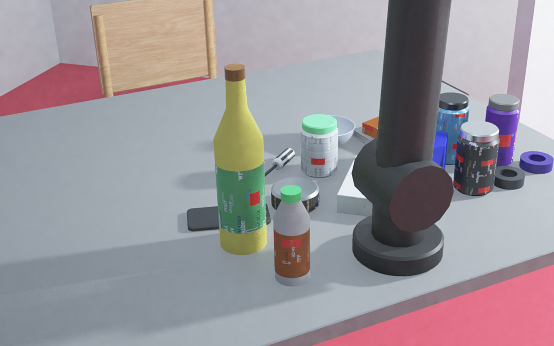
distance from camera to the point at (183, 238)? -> It's 49.3 inches away.
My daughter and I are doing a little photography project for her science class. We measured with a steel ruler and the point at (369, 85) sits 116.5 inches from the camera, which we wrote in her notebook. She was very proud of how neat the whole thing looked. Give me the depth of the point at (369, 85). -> Based on your figure, 116.5 inches.
